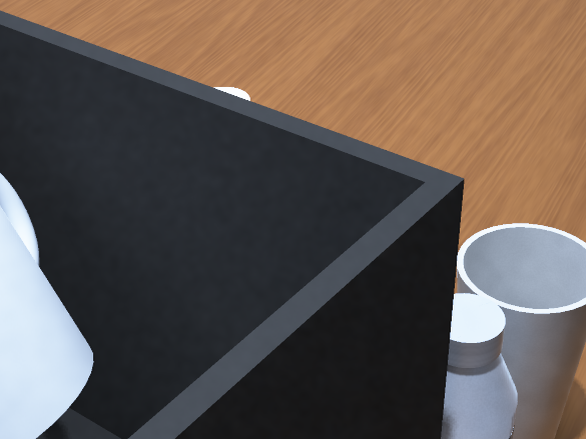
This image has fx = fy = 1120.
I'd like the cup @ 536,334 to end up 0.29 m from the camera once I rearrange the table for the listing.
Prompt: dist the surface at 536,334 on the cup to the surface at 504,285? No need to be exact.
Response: 0.06 m

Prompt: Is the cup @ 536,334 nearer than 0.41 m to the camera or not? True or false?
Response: false

